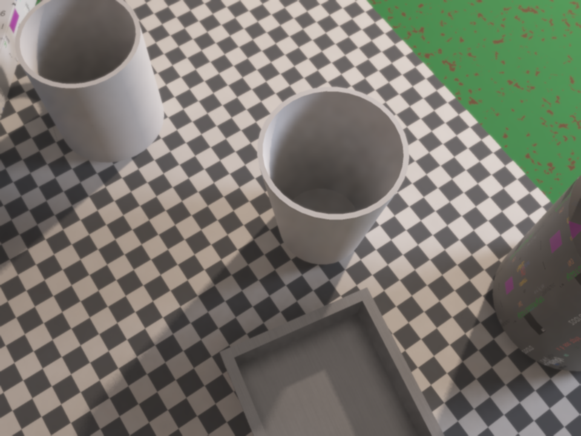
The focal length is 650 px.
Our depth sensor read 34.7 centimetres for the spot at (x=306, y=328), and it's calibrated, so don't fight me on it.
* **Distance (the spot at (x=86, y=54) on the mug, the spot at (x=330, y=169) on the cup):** 17.1 centimetres.
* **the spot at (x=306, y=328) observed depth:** 34.7 centimetres.
